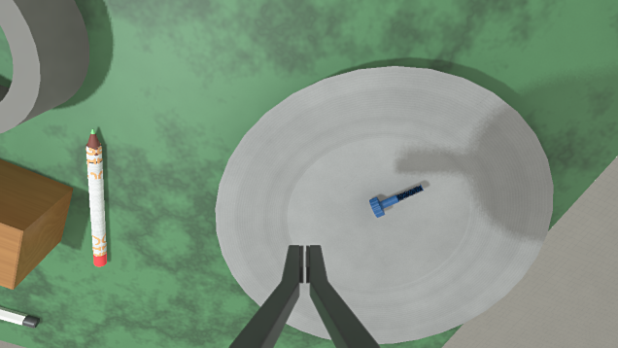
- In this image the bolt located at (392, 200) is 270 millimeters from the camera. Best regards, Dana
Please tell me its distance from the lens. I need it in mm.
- 270 mm
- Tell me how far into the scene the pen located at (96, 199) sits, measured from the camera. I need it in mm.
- About 282 mm
